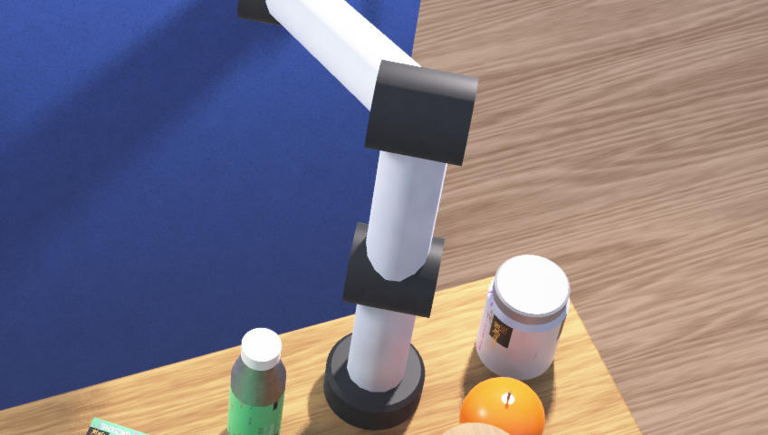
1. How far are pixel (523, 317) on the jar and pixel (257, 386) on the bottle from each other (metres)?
Approximately 0.23 m.
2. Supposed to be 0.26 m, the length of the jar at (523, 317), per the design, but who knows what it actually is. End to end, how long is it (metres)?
Approximately 0.11 m.
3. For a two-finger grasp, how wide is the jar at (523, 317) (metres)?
Approximately 0.07 m.
